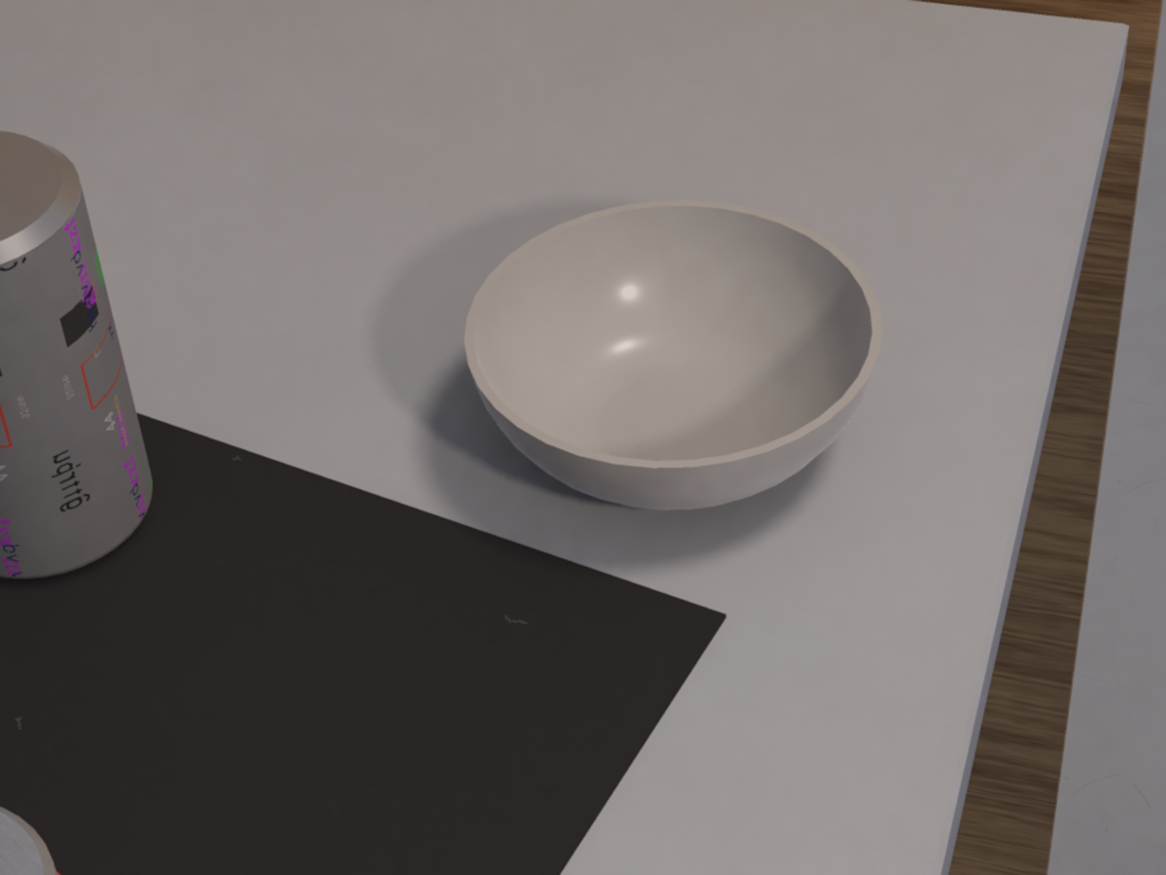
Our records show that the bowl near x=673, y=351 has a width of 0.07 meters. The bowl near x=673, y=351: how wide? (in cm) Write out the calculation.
Real span ≈ 7.0 cm, as given
So the width is 7.0 cm.
